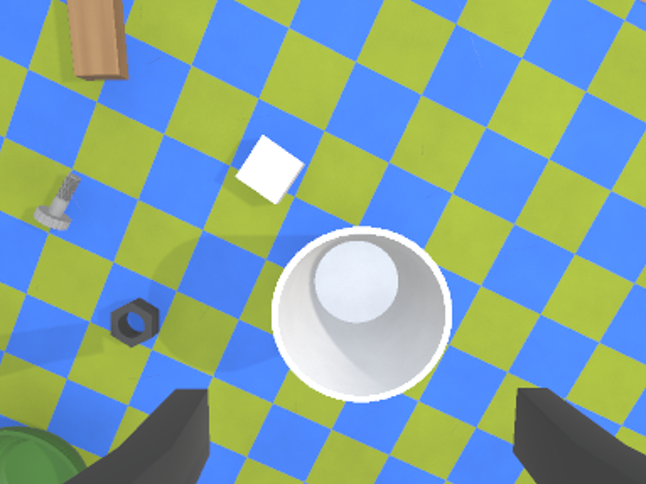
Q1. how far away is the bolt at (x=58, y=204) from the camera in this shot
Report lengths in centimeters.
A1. Around 29.4 cm

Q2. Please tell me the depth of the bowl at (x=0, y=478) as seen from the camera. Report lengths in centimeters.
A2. Around 32.5 cm

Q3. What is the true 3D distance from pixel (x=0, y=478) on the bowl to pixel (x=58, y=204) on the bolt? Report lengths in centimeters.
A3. Around 19.5 cm

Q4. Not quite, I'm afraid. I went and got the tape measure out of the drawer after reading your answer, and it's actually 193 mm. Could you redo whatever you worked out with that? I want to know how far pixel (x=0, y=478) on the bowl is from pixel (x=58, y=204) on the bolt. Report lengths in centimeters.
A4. 19.3 cm

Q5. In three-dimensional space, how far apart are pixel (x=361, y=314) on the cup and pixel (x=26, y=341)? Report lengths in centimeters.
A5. Around 21.9 cm

